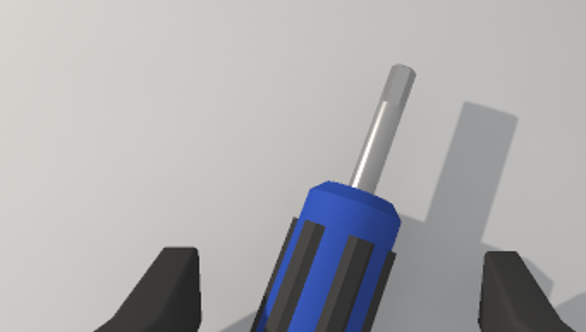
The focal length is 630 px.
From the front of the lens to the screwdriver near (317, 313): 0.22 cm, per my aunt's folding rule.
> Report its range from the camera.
About 13 cm, going by the photo. Is 0.22 cm a typo?
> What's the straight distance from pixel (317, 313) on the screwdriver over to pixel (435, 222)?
The distance is about 4 cm.
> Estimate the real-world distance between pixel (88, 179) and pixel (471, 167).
~10 cm
